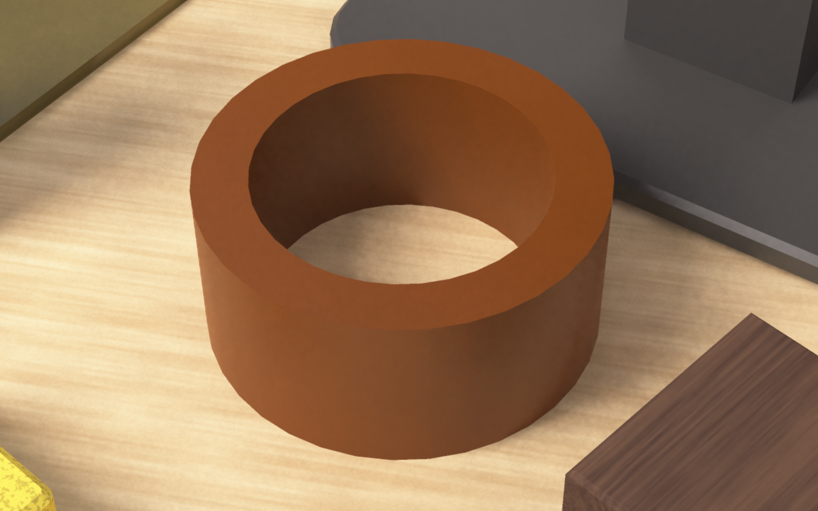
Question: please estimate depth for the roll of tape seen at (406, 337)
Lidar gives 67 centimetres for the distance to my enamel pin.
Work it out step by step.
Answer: True size ~ 10.0 cm
Edge pixels: (195, 232), (605, 266)
Apparent size = sqrt((605 - 195)**2 + (266 - 232)**2) = 411 px
Focal length ~ 1750 px
Distance = focal length * true size / apparent size = 1750 * 10.0 / 411 = 42.6 cm
